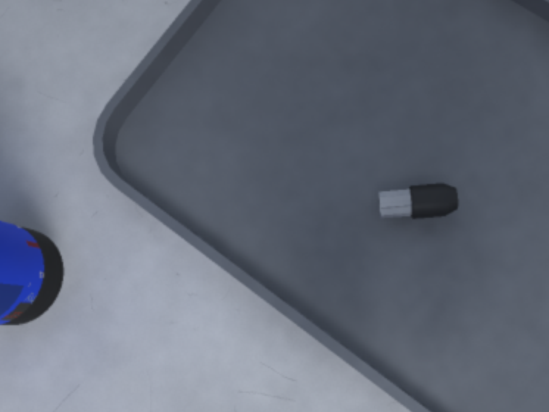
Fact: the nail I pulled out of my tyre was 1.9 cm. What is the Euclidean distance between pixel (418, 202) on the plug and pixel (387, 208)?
1.5 cm
